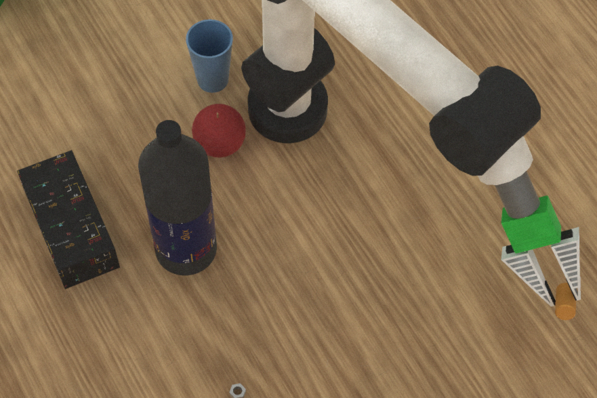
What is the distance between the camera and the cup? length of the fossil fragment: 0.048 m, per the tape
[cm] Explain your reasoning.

Actual span ≈ 10.8 cm
Edge pixels: (209, 20), (209, 91)
Span in the image = 91 - 20 = 71 px
Focal length ≈ 1260 px
Distance = focal length × actual span / span in the image = 1260 × 10.8 / 71 = 191.7 cm
